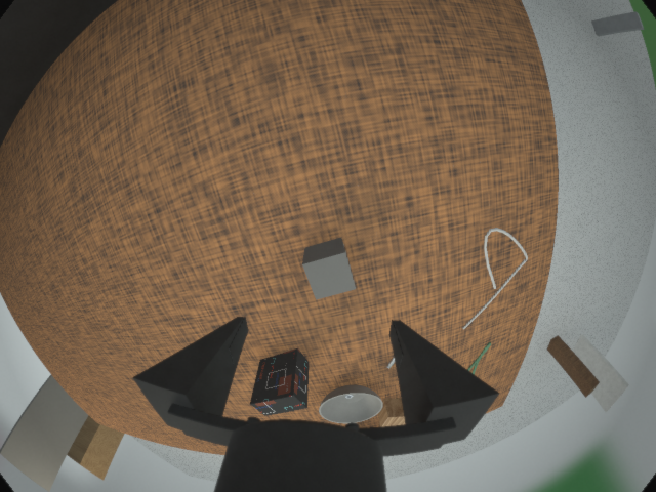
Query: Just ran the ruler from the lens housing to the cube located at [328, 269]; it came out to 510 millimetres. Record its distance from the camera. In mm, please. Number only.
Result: 510
